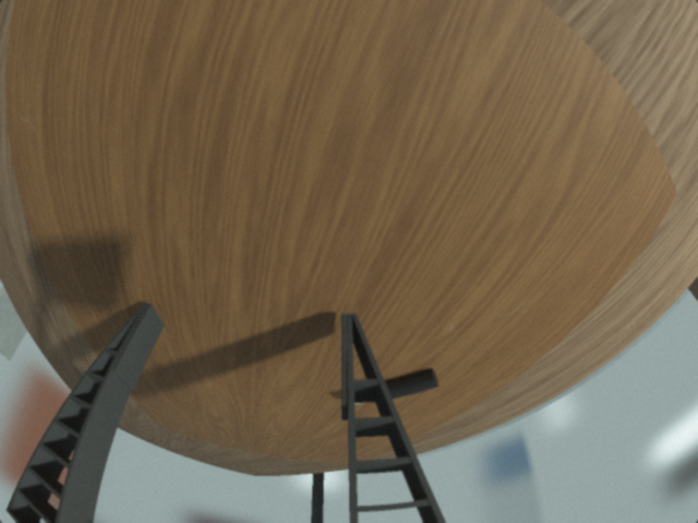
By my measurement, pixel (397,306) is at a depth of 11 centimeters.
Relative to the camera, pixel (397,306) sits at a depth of 11 centimeters.
